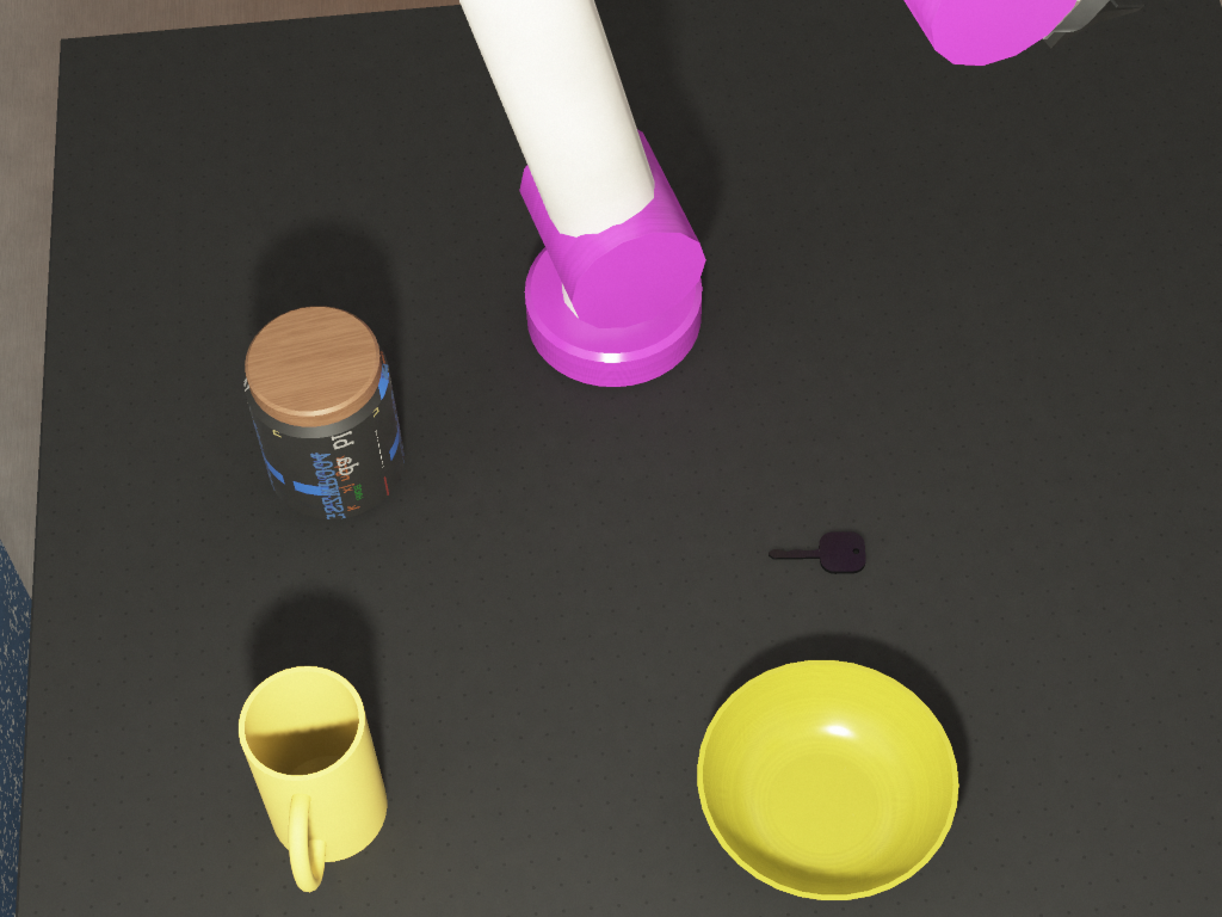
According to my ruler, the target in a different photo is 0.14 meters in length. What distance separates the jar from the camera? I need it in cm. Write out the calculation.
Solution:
True size ≈ 13.3 cm
Edge pixels: (296, 310), (355, 514)
Size in the image = √((355 − 296)² + (514 − 310)²) = 212 px
Focal length ≈ 2140 px
Distance from the camera = focal length × true size ÷ size in the image = 2140 × 13.3 ÷ 212 = 134.3 cm
